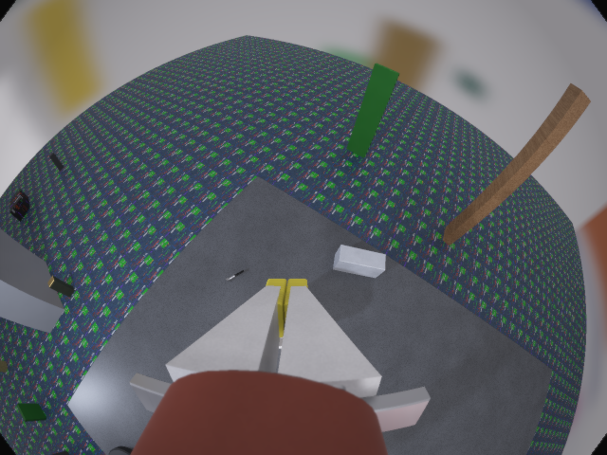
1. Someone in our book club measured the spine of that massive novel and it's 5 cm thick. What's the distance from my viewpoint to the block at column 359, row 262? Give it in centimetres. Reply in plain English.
The z-distance from the camera to the block at column 359, row 262 is 40 cm.
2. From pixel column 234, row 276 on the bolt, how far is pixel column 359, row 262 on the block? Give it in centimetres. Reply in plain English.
The segment joining pixel column 234, row 276 on the bolt and pixel column 359, row 262 on the block has a length of 23 cm.
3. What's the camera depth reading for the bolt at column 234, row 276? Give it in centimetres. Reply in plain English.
The camera is separated from the bolt at column 234, row 276 by 40 cm.
